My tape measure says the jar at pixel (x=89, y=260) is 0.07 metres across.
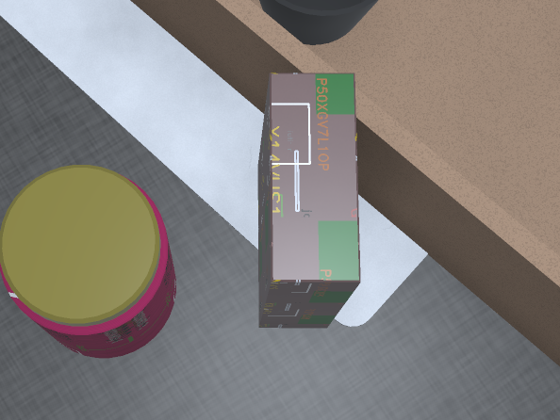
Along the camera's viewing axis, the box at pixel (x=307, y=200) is 0.47 metres out.
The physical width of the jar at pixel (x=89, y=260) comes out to 0.07 metres.
